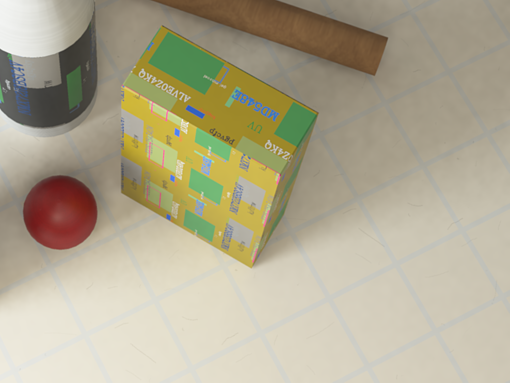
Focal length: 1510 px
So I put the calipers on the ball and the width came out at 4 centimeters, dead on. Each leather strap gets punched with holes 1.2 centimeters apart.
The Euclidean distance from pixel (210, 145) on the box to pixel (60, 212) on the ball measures 13 centimeters.
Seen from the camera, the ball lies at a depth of 81 centimeters.
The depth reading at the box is 71 centimeters.
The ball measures 4 centimeters across.
